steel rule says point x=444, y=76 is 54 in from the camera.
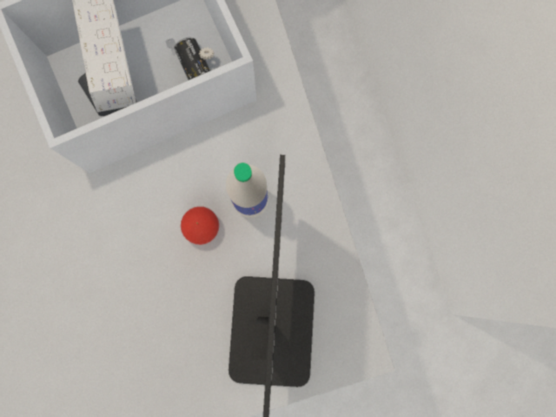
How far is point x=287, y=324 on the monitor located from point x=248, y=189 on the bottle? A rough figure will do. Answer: Approx. 13 in
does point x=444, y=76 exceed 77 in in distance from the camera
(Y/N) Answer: N
